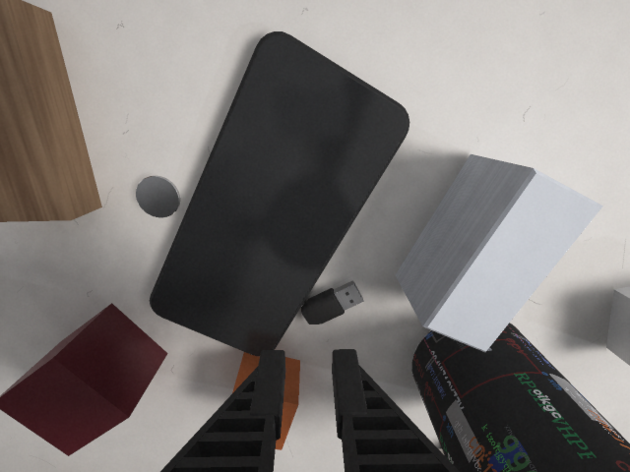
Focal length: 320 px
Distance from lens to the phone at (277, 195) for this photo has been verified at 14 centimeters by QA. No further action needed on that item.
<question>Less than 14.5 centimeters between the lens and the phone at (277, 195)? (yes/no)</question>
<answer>yes</answer>
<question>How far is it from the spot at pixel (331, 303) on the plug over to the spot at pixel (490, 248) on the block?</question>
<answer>approx. 7.7 centimeters</answer>
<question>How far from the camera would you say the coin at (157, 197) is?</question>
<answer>approx. 14.6 centimeters</answer>
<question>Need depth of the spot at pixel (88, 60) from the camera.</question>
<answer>approx. 12.8 centimeters</answer>
